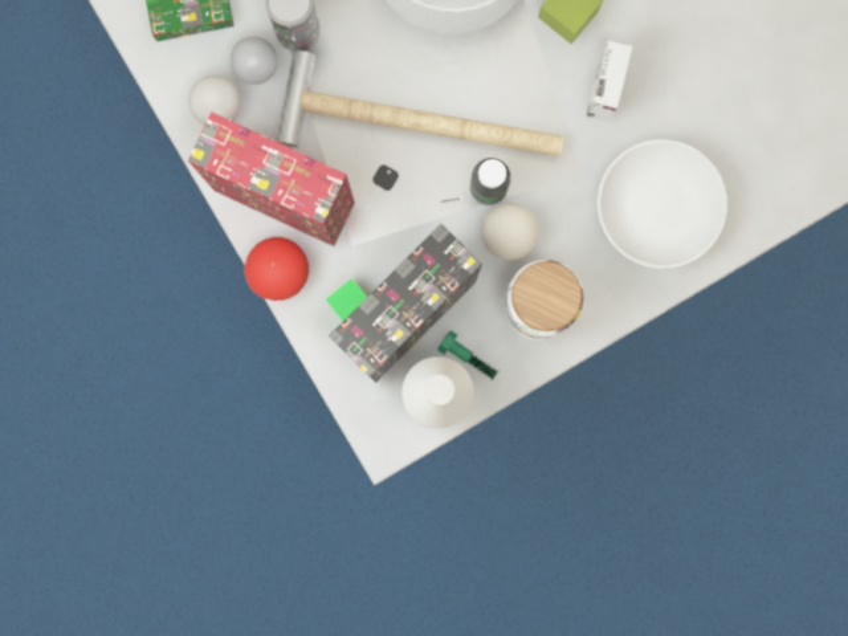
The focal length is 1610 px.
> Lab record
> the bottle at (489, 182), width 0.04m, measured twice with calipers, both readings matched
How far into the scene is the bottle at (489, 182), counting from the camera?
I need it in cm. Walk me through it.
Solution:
True span = 4.0 cm (from the question)
Edges: (471, 177), (508, 185)
Span in the image = √((508 − 471)² + (185 − 177)²) = 38 px
Depth = focal length × true span / span in the image = 1610 × 4.0 / 38 = 169.5 cm
